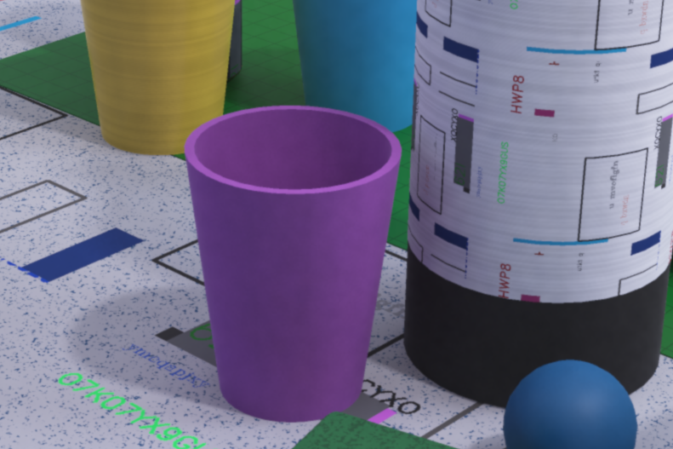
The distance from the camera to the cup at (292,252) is 54.3 centimeters.
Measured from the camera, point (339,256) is 54.8 centimeters away.
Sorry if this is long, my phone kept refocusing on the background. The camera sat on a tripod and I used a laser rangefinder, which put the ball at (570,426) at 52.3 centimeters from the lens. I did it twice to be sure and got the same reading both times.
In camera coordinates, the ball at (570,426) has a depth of 52.3 centimeters.
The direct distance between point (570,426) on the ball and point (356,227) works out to 8.7 centimeters.
